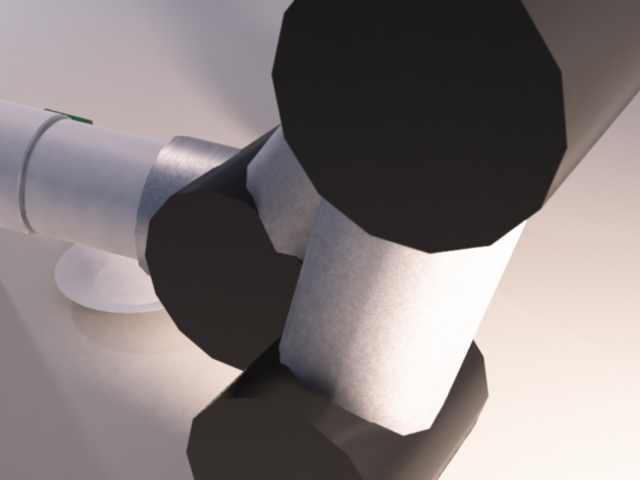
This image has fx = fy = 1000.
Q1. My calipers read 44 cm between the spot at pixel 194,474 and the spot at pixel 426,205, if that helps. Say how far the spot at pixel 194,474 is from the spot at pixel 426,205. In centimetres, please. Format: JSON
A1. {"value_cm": 44}

